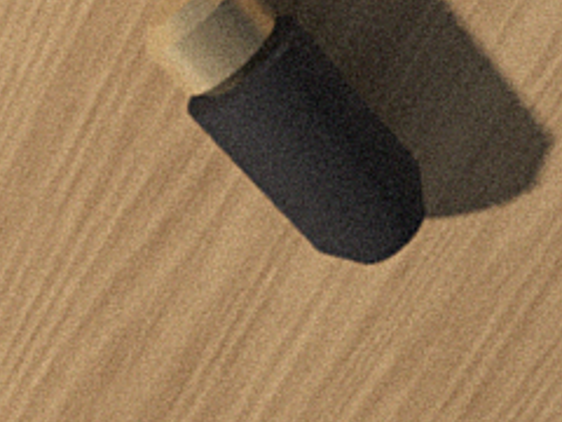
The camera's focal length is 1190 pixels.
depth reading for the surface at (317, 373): 221 mm.
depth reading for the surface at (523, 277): 214 mm.
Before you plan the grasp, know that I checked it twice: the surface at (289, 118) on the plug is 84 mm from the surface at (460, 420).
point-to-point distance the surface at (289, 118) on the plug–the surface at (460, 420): 84 mm.
